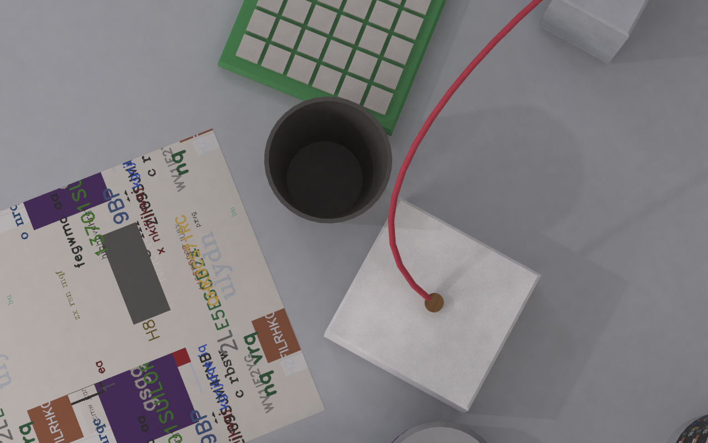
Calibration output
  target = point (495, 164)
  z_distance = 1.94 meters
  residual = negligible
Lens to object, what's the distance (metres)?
The camera is 1.94 meters from point (495, 164).
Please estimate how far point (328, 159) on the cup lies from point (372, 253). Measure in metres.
It comes to 0.1 meters.
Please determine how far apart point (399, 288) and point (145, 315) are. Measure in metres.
Straight line: 0.22 meters.
